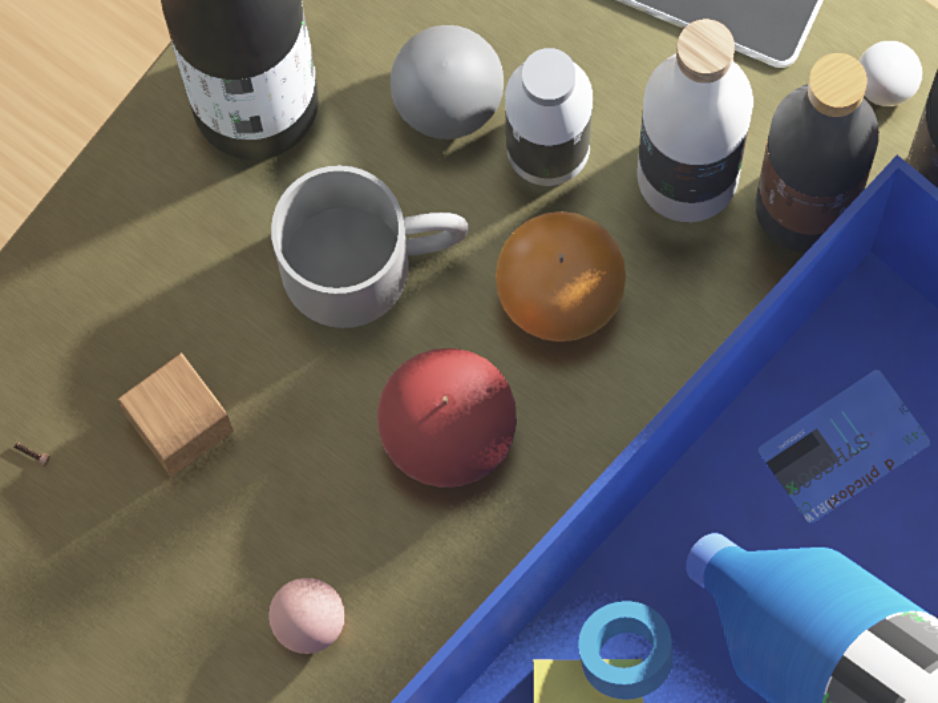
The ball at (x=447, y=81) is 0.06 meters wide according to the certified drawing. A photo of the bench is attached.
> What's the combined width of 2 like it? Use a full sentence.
Going by the figure you gave, it's 0.12 meters.
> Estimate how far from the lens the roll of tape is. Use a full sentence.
The roll of tape is at a depth of 1.88 meters.
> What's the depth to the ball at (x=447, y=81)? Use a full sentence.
Relative to the camera, the ball at (x=447, y=81) sits at a depth of 1.94 meters.
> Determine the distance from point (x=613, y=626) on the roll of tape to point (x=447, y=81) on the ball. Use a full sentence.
A string stretched from point (x=613, y=626) on the roll of tape to point (x=447, y=81) on the ball would measure 0.3 meters.
